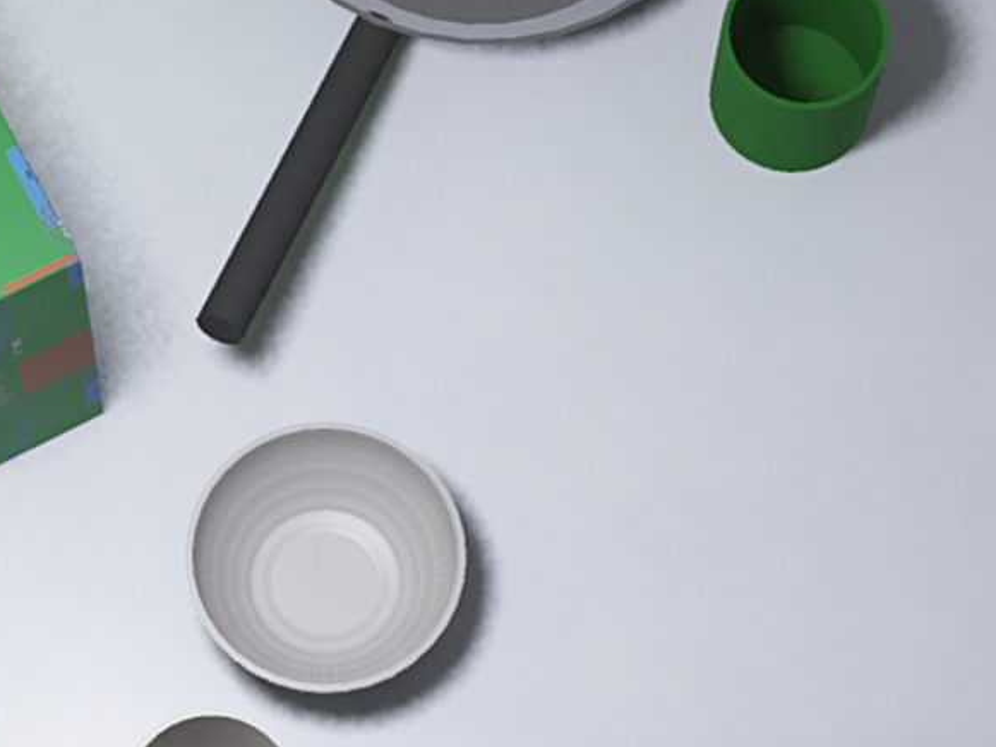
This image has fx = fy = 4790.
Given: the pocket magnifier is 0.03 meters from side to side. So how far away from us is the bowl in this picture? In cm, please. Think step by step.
Real size ≈ 11.8 cm
Endpoints: (228, 459), (423, 654)
Size in pixels = √((423 − 228)² + (654 − 459)²) = 276 px
Depth = focal length × real size / size in pixels = 4790 × 11.8 / 276 = 204.8 cm
